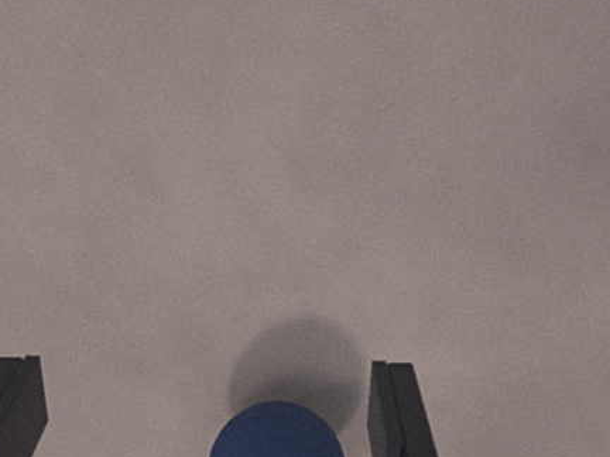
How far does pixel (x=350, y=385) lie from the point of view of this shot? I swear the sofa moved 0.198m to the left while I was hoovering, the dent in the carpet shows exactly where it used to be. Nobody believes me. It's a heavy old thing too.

0.227m

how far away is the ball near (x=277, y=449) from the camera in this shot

0.198m

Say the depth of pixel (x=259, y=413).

0.208m

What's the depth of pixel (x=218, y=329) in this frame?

0.22m

